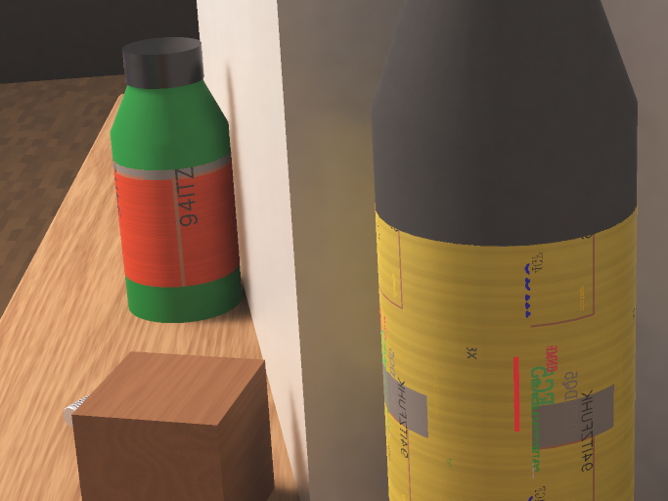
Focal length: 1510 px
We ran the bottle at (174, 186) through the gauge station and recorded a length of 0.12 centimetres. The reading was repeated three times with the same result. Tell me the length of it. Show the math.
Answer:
0.12 centimetres can't be right, so I'll go by the picture.
Distance ~ 58.2 cm
Endpoints: (160, 38), (187, 321)
Apparent size = sqrt((187 - 160)**2 + (321 - 38)**2) = 284 px
Real size = distance * apparent size / focal length = 58.2 * 284 / 1510 = 10.9 cm
